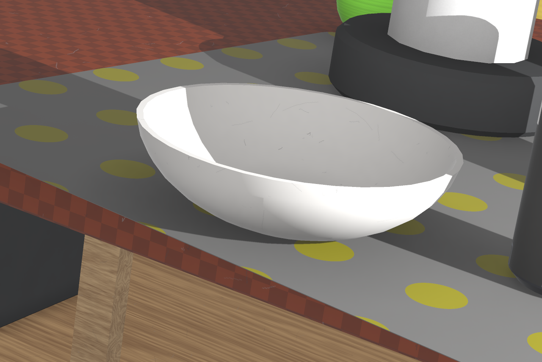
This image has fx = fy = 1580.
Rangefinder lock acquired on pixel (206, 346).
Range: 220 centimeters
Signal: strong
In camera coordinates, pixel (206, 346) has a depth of 220 centimeters.
